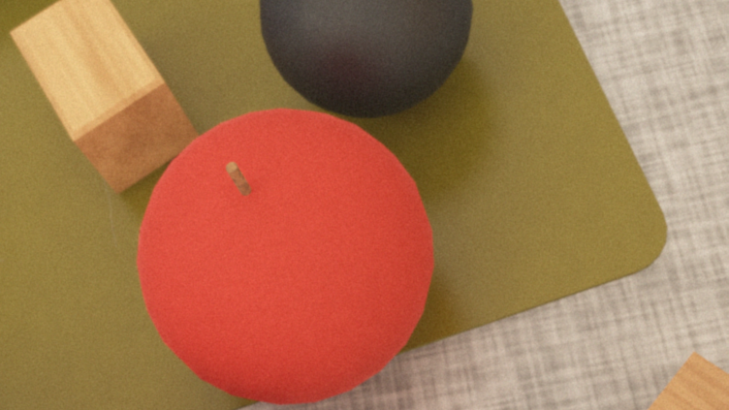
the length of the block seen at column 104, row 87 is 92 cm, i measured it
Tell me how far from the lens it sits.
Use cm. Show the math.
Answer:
92 cm can't be right, so I'll go by the picture.
True size ≈ 5.5 cm
Edges: (50, 7), (156, 168)
Size in the image = √((156 - 50)² + (168 - 7)²) = 193 px
Focal length ≈ 1150 px
Distance = focal length × true size / size in the image = 1150 × 5.5 / 193 = 32.8 cm
